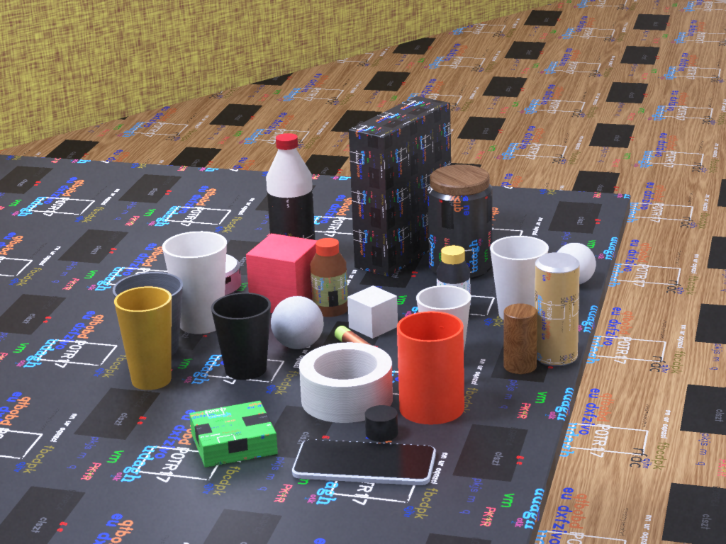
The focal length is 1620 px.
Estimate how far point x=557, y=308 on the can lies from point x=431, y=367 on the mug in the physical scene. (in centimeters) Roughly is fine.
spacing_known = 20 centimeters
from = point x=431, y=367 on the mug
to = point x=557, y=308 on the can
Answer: 20 centimeters
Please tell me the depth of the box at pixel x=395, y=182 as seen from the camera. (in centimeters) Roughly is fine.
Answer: 220 centimeters
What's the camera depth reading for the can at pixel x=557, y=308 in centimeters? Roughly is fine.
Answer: 195 centimeters
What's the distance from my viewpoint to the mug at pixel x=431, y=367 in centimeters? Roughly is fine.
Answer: 184 centimeters
